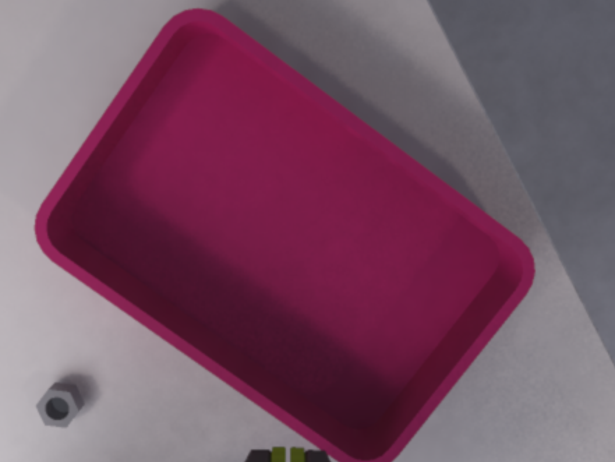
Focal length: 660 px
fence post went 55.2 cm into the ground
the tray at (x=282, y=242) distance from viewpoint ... 44.4 cm
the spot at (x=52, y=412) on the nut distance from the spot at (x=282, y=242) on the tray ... 19.7 cm
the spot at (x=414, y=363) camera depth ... 45.8 cm
